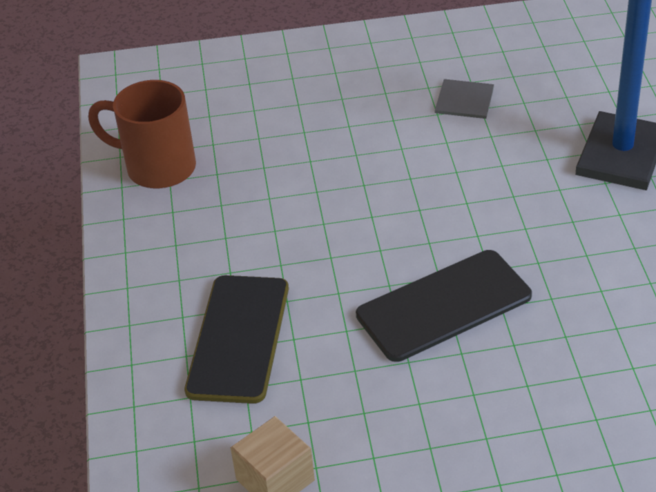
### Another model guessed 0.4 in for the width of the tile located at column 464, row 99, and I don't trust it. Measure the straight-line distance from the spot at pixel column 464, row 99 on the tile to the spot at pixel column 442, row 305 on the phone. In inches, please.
12.1

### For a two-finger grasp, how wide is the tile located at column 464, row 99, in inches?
2.2

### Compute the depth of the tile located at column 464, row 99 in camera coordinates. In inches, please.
56.6

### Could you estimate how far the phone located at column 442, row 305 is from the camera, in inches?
47.7

